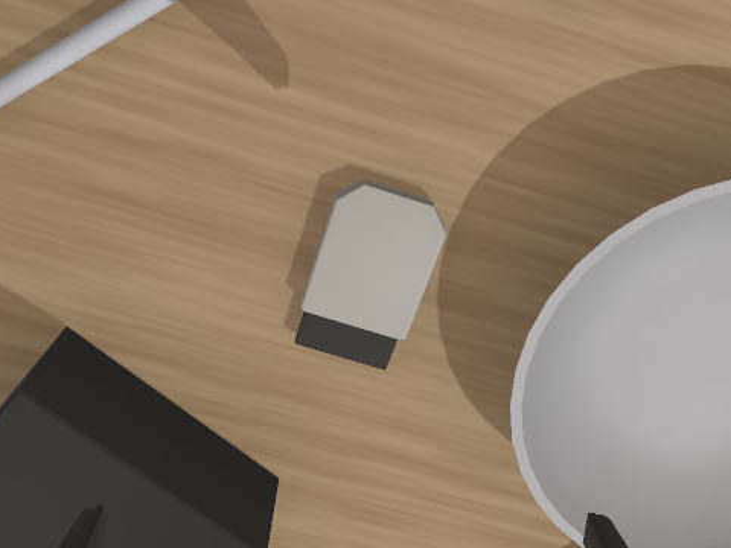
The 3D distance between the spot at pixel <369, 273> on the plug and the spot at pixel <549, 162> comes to 2.3 inches.
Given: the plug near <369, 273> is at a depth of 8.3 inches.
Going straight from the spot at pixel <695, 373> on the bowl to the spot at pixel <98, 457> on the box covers 6.4 inches.
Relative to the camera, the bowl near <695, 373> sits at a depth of 8.9 inches.
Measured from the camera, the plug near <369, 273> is 8.3 inches away.
